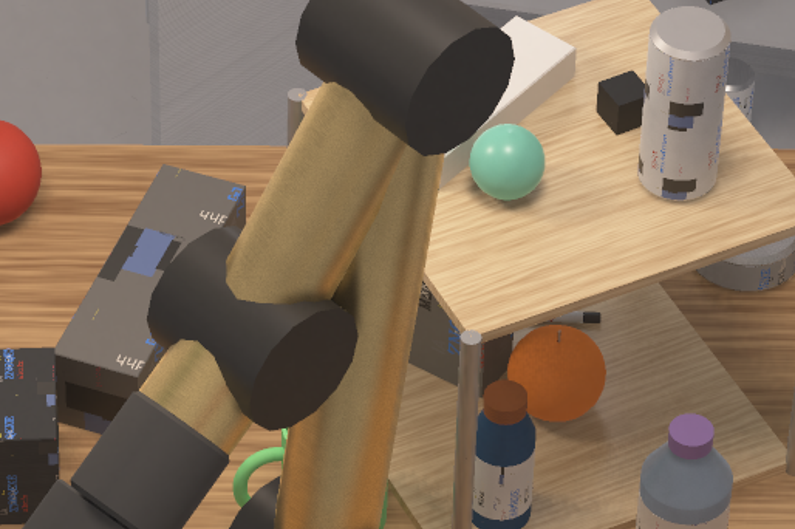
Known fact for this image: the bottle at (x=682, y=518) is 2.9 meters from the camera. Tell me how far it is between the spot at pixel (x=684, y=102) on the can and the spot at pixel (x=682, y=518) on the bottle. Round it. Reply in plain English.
I get 0.3 meters.
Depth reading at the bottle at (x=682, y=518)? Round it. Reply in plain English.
It's 2.9 meters, as stated.
